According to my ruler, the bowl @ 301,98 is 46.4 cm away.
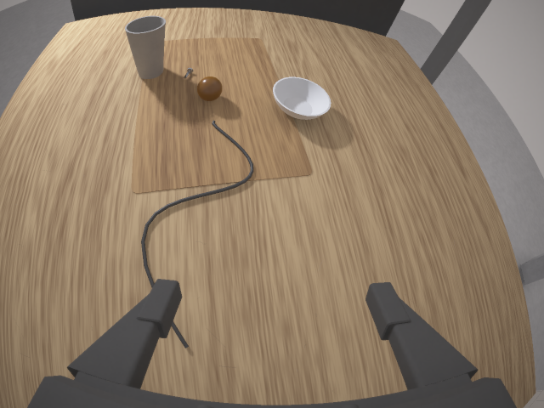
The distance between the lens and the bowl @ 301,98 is 46.4 cm.
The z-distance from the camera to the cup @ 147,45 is 35.5 cm.
